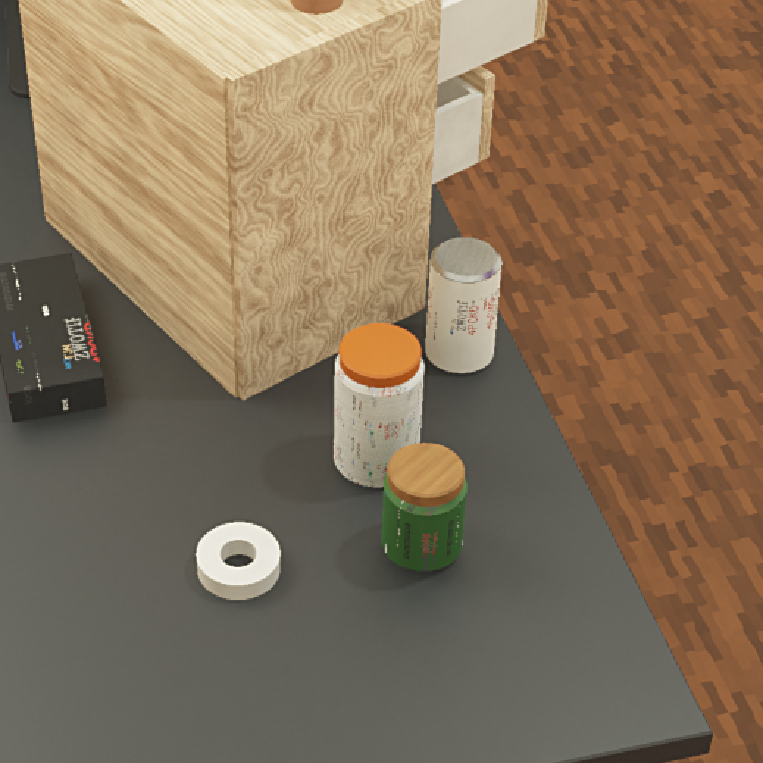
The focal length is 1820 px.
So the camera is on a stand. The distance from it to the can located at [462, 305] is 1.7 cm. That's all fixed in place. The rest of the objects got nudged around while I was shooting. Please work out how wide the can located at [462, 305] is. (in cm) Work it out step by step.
1.7 cm can't be right, so I'll go by the picture.
Distance ≈ 170.1 cm
Edges: (427, 303), (496, 307)
Apparent size = √((496 − 427)² + (307 − 303)²) = 69 px
Actual size = distance × apparent size ÷ focal length = 170.1 × 69 ÷ 1820 = 6.4 cm
